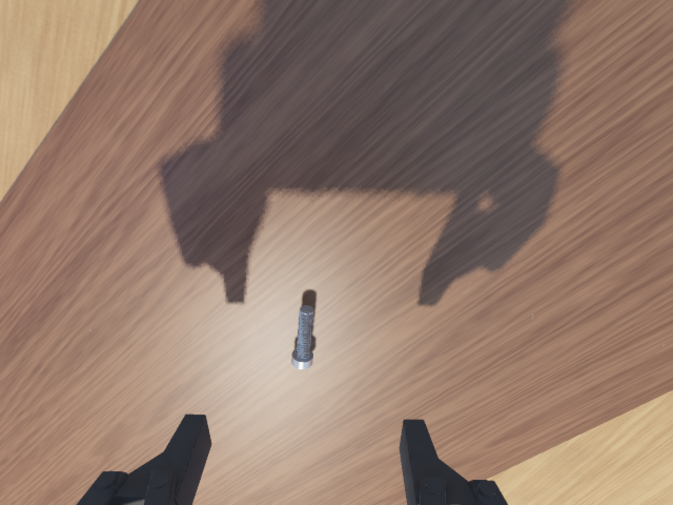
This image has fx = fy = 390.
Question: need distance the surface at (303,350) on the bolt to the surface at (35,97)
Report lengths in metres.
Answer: 0.128 m

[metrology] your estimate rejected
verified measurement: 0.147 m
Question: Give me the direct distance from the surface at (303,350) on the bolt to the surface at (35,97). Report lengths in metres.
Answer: 0.147 m

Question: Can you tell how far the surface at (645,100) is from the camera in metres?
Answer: 0.141 m

